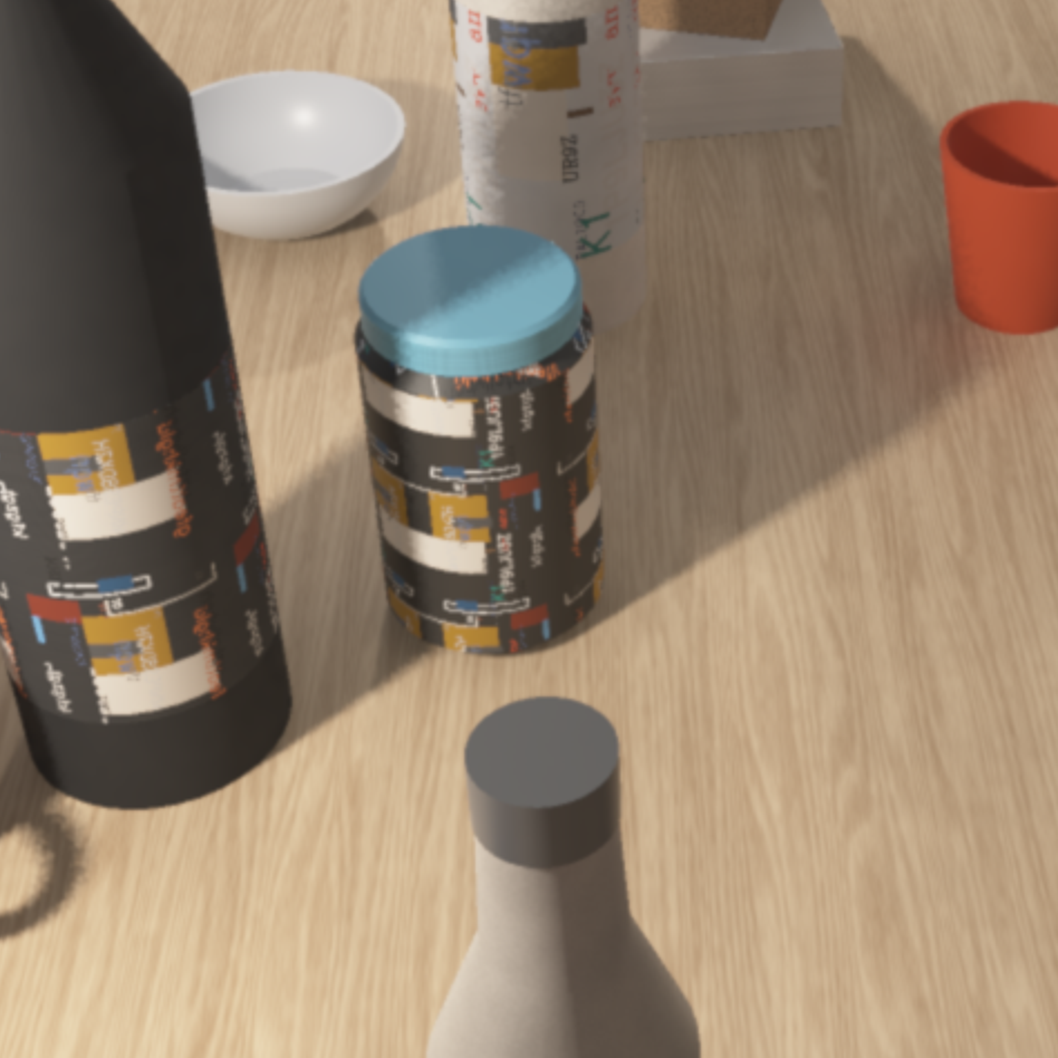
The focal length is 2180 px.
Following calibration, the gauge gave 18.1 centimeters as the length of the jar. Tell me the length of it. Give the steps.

Actual size = 18.1 cm (your figure)
Answer: 18.1 cm
